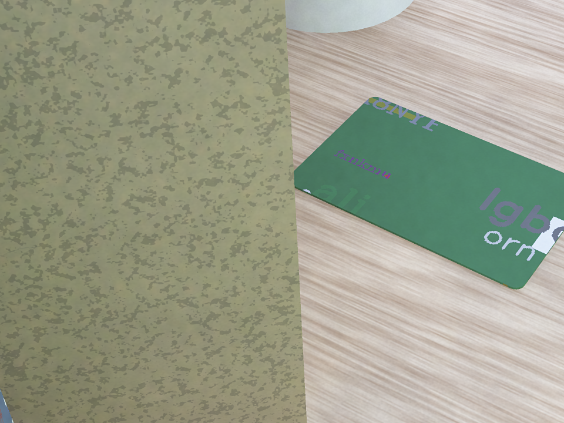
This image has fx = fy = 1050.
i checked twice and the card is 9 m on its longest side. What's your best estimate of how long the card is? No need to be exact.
That 9 m doesn't fit this picture. I'd estimate 9 centimetres.
